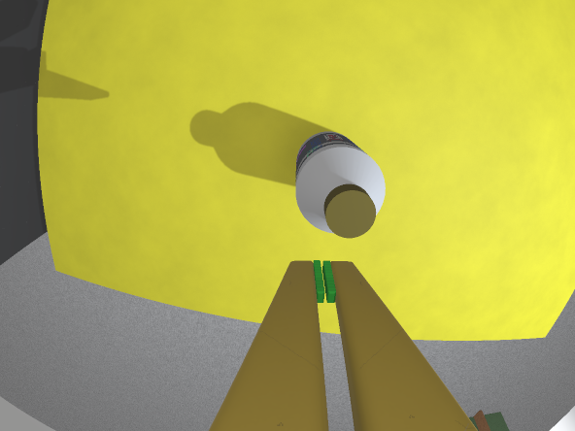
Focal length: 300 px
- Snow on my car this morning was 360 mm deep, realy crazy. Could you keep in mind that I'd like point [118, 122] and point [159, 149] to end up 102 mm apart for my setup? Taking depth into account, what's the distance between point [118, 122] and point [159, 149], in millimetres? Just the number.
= 62
